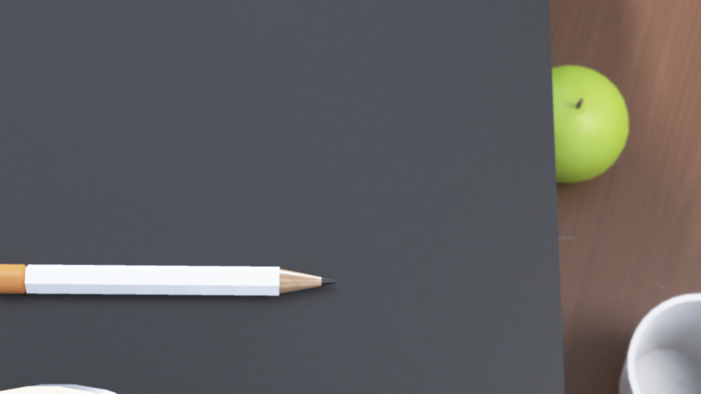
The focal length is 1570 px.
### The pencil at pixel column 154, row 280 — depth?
16.2 in

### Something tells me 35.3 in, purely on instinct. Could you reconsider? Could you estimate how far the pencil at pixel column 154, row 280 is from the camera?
16.2 in

